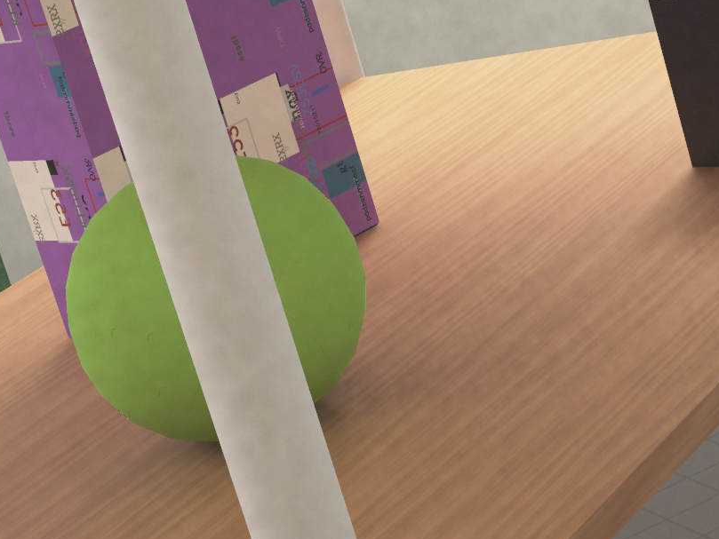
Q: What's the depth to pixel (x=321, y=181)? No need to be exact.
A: That's 67 centimeters.
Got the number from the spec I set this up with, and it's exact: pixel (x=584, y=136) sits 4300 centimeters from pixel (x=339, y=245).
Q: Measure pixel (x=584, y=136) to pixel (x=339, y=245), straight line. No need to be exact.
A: I think there's been a mix-up: it looks like 20 centimeters, not 4300 centimeters.
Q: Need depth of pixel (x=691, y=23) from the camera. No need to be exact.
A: Its depth is about 62 centimeters.
